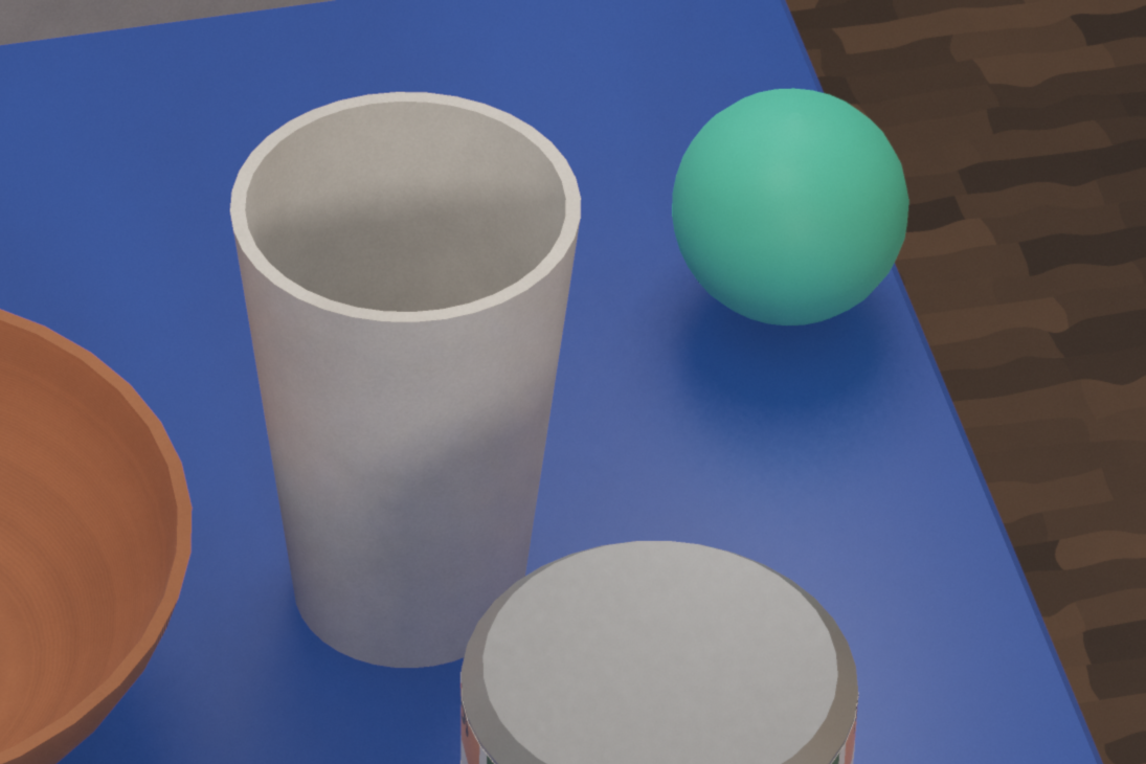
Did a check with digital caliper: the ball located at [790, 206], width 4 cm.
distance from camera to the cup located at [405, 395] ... 80 cm
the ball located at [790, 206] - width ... 4 cm
